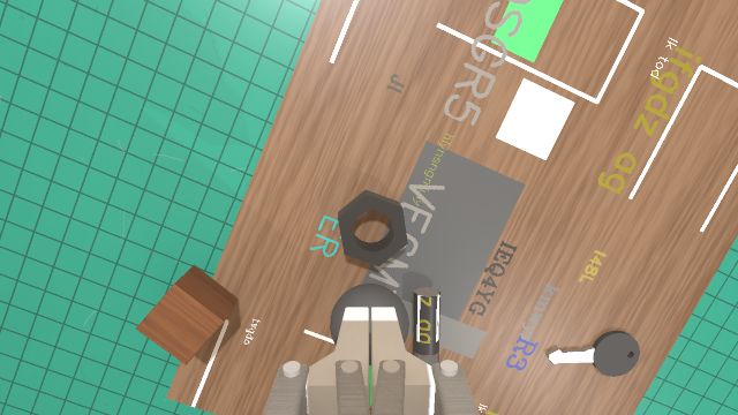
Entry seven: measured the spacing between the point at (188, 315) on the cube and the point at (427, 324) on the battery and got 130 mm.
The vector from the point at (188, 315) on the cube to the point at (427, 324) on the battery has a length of 130 mm.
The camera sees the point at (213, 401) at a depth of 271 mm.
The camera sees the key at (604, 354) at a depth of 277 mm.
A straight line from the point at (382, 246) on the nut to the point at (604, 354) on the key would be 162 mm long.
